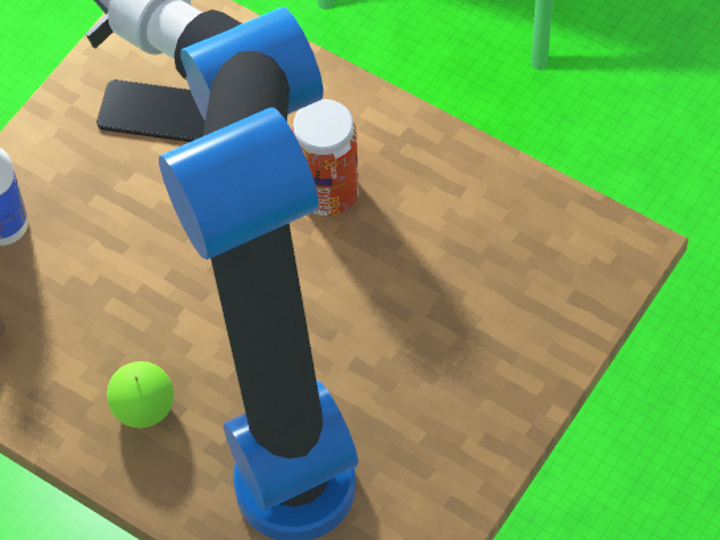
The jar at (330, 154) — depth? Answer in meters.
The depth is 2.3 m.
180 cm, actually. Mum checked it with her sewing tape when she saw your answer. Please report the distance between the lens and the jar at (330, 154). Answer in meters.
1.8 m.
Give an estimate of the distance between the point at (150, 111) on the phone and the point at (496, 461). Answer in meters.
Straight line: 0.46 m.
